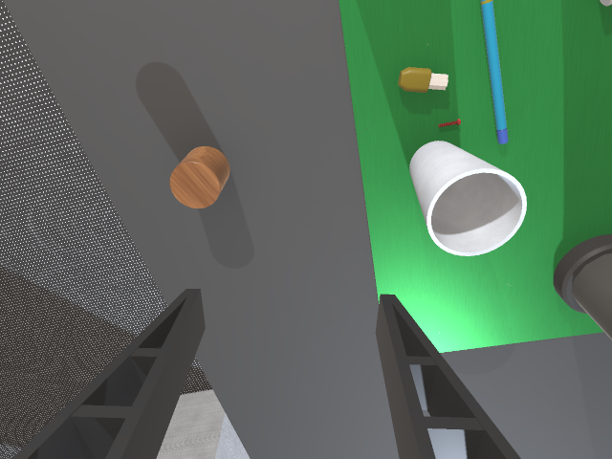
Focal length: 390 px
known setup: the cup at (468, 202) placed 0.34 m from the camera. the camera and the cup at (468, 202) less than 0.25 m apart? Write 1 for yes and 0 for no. 0
